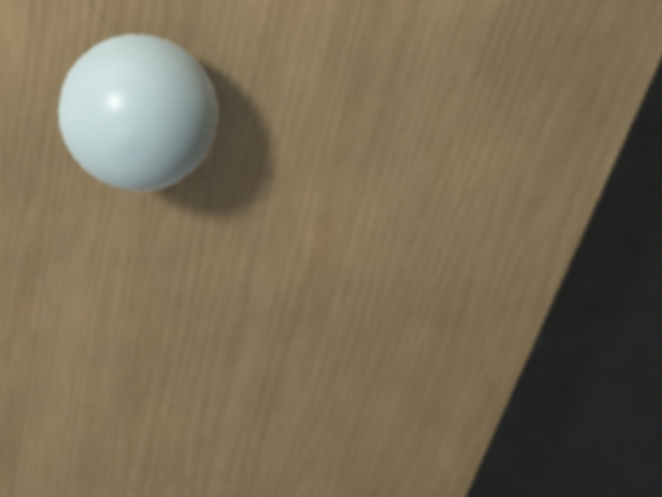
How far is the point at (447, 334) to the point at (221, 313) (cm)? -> 7.8 centimetres
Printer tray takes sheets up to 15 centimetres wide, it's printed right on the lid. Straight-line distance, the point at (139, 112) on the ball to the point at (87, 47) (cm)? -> 4.7 centimetres
